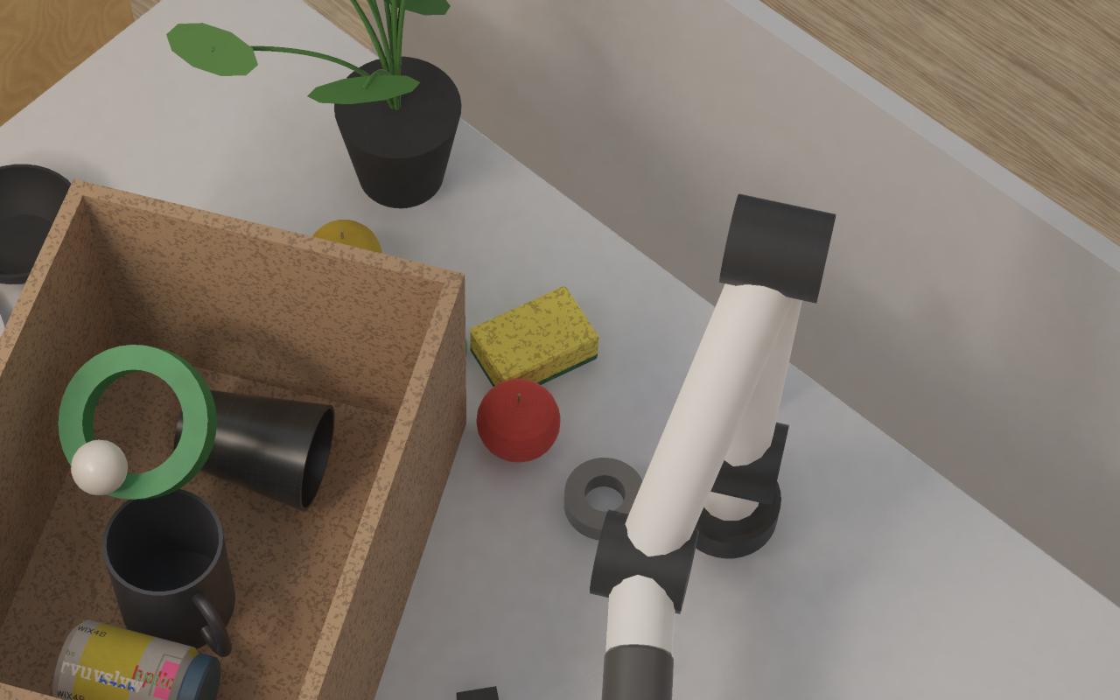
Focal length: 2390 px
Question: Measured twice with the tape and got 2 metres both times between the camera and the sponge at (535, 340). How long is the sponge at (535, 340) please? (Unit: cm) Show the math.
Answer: Distance = 200.0 cm (from the question)
Endpoints: (481, 368), (587, 319)
Apparent span = sqrt((587 - 481)^2 + (368 - 319)^2) = 117 px
Real span = distance * apparent span / focal length = 200.0 * 117 / 2390 = 9.8 cm
